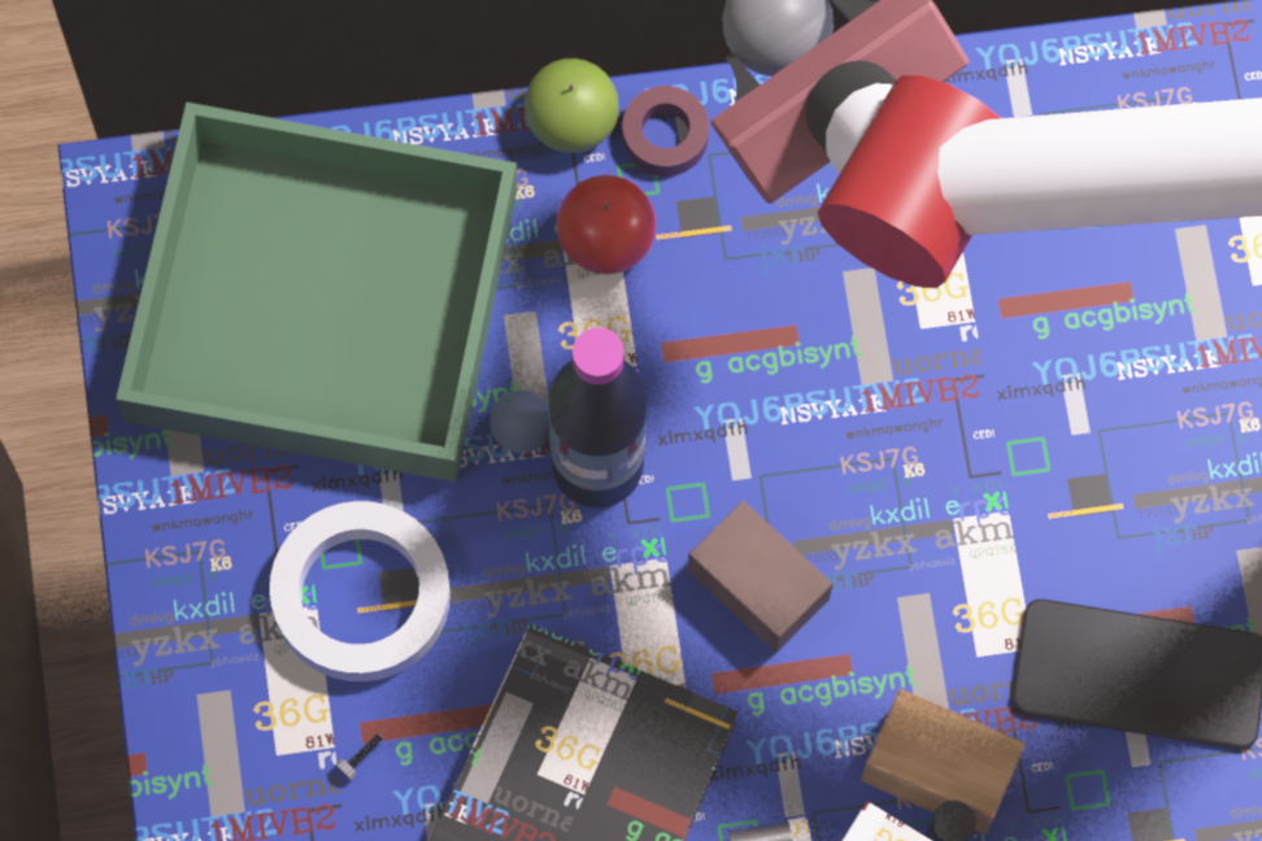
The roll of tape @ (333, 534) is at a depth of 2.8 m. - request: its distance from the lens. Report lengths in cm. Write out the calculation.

Depth ≈ 280.0 cm (your figure)
Answer: 280.0 cm
